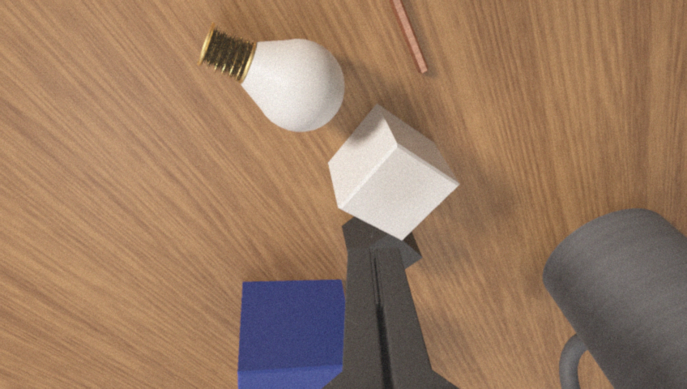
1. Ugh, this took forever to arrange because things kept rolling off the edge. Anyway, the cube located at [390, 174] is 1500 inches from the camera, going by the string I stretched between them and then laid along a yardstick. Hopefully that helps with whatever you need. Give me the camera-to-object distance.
Roughly 5.6 inches. The 1500 inches figure must have the wrong number or unit.
